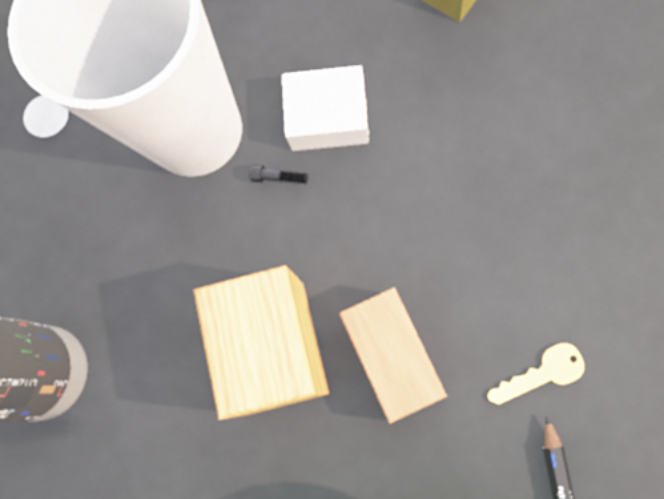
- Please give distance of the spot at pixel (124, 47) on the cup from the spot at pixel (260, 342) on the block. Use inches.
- 6.2 inches
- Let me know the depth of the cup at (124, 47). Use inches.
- 11.4 inches
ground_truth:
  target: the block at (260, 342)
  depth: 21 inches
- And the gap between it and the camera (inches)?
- 21 inches
